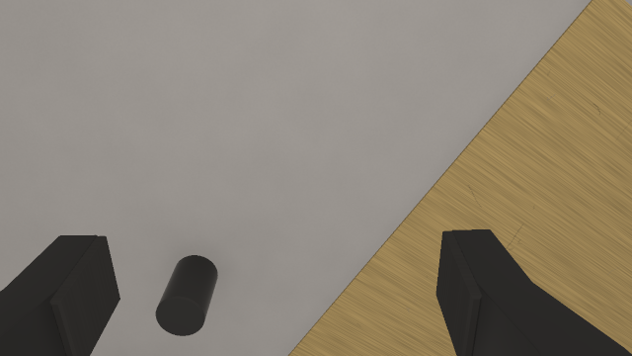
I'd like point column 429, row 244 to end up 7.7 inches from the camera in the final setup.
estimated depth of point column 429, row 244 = 9.5 inches
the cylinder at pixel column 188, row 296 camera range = 8.5 inches
